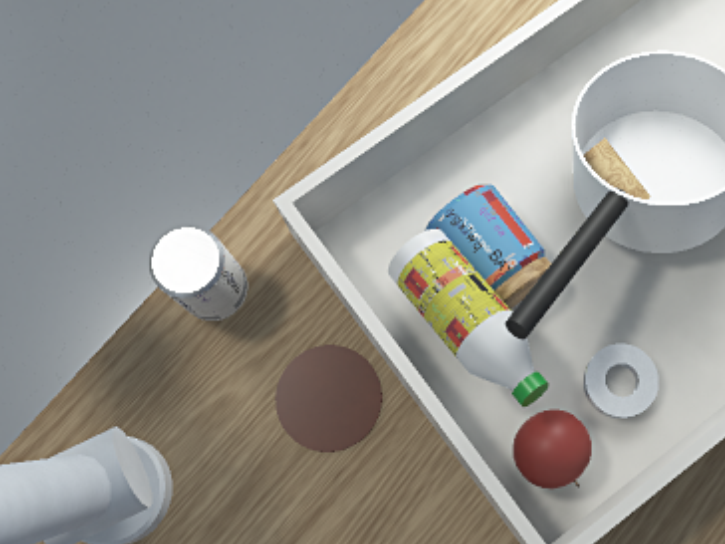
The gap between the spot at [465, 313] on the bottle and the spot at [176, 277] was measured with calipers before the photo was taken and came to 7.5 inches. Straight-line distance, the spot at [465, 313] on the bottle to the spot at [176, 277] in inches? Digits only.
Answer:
7.5
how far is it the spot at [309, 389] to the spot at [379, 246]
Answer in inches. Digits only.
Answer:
4.6
